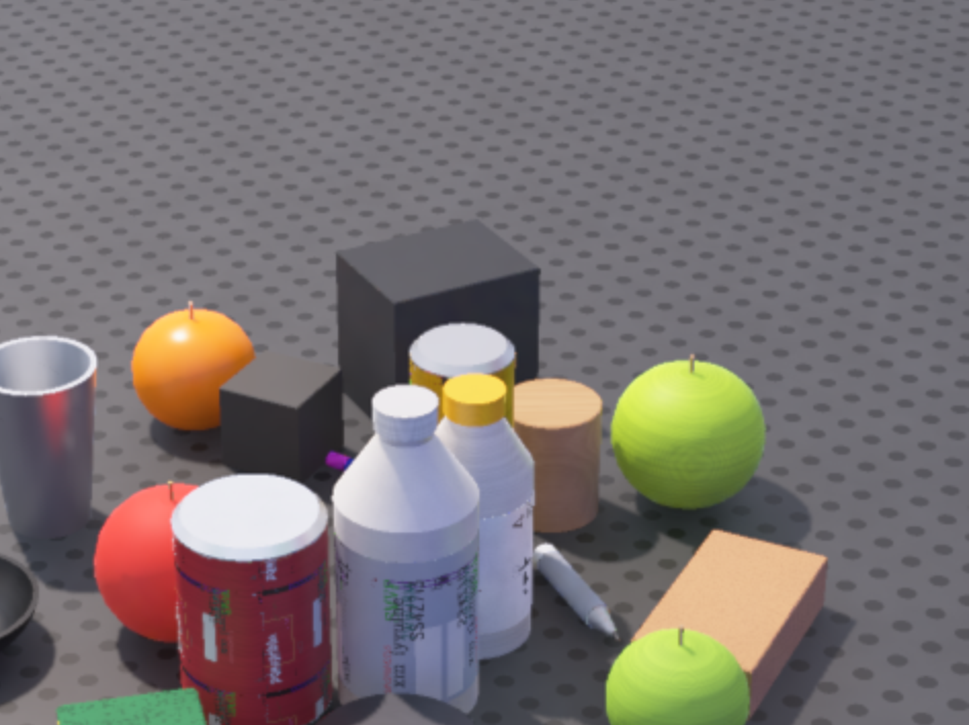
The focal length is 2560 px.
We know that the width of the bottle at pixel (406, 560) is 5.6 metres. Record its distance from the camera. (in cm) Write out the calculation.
5.6 metres can't be right, so I'll go by the picture.
Actual span ≈ 6.7 cm
Endpoints: (334, 549), (478, 549)
Span in pixels = 478 − 334 = 144 px
Distance from the camera = focal length × actual span / span in pixels = 2560 × 6.7 / 144 = 119.1 cm
